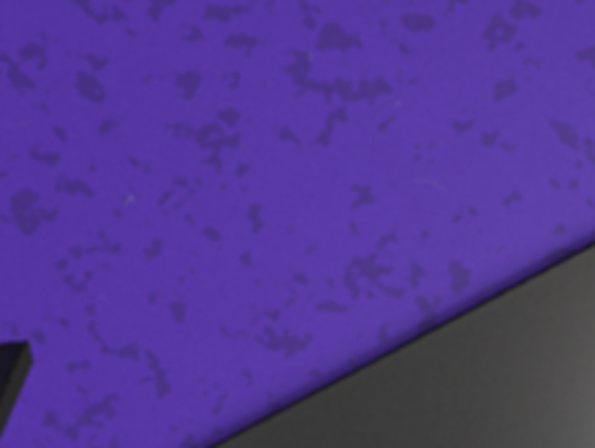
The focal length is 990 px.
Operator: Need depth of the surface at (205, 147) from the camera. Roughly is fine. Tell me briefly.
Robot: Around 0.25 metres.
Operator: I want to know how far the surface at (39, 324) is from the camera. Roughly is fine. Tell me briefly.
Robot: 0.27 metres or so.
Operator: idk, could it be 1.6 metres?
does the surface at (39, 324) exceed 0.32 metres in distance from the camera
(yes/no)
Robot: No
